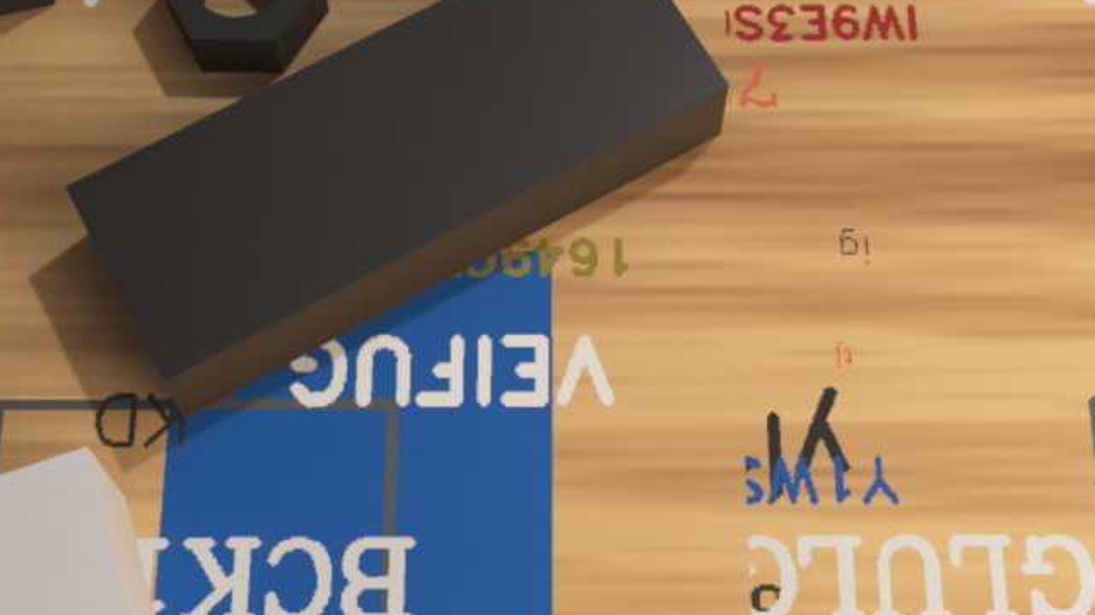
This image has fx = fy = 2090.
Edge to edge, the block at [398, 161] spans 4.2 centimeters.
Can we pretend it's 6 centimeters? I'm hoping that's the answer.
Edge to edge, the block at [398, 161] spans 4.2 centimeters.
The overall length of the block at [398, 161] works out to 10.5 centimeters.
